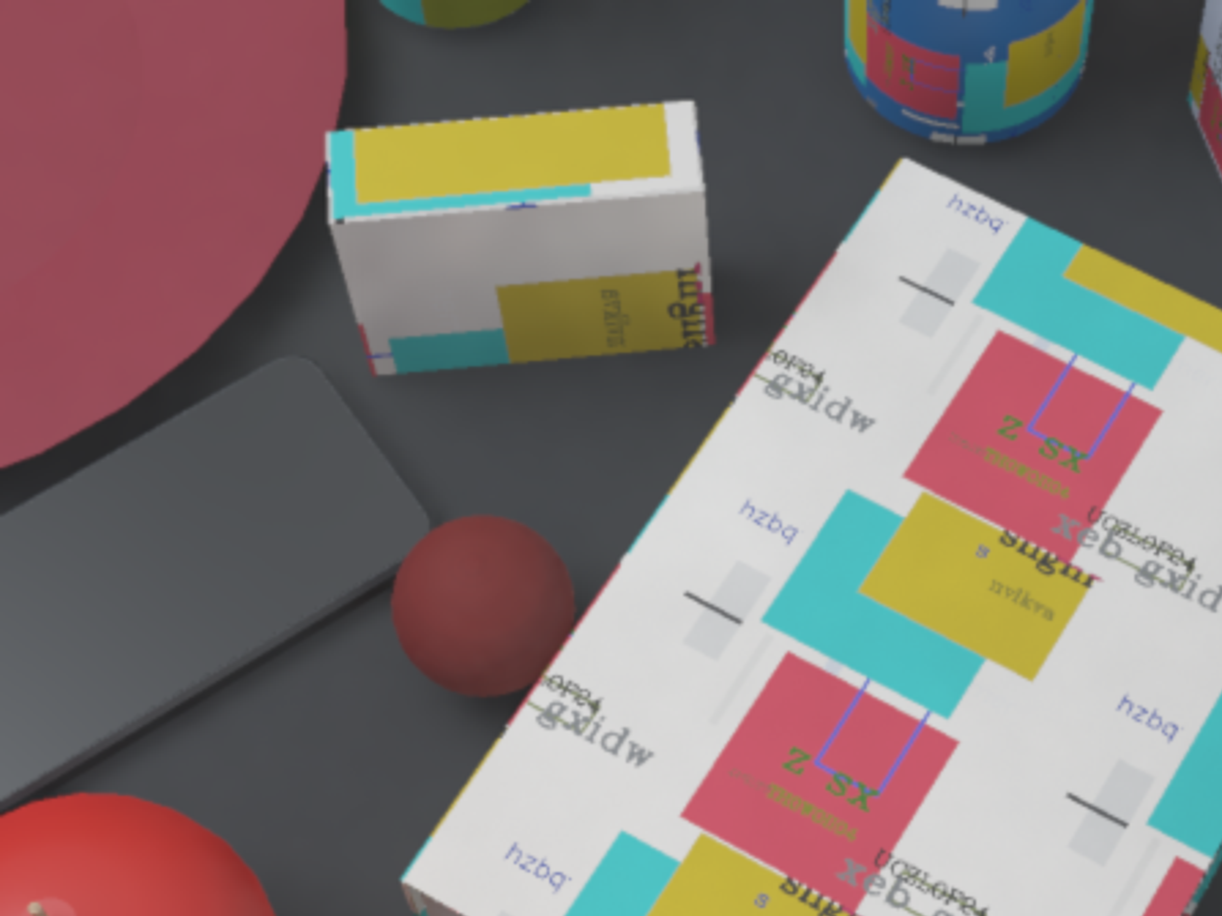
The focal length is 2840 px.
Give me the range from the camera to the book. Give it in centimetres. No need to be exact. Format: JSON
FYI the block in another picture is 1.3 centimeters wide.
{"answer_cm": 65}

